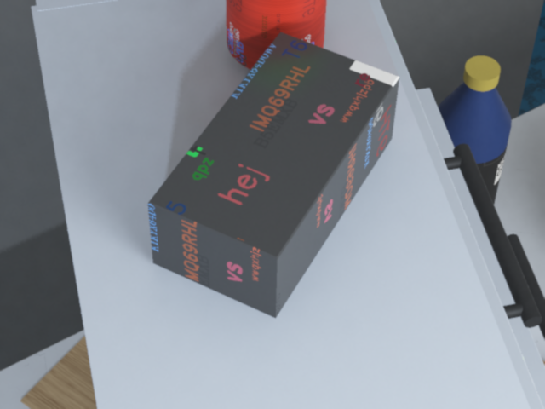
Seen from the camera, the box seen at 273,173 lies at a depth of 70.8 cm.
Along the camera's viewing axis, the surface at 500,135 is 118.8 cm out.
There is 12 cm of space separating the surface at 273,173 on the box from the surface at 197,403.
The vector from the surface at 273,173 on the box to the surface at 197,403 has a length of 12 cm.
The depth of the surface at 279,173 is 68.2 cm.
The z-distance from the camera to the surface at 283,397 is 65.8 cm.
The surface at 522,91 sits 184.7 cm from the camera.
